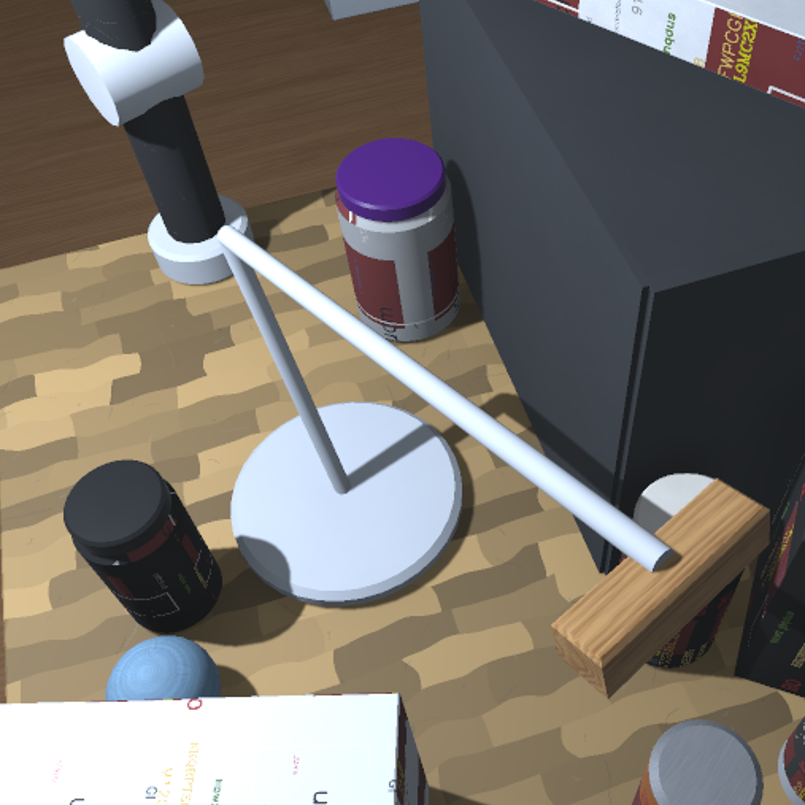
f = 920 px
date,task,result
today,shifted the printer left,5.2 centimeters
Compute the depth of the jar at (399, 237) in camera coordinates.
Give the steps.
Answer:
True span ≈ 15.8 cm
Endpoints: (382, 141), (422, 338)
Apparent span = √((422 - 382)² + (338 - 141)²) = 201 px
Distance from the camera = focal length · true span / apparent span = 920 · 15.8 / 201 = 72.3 cm
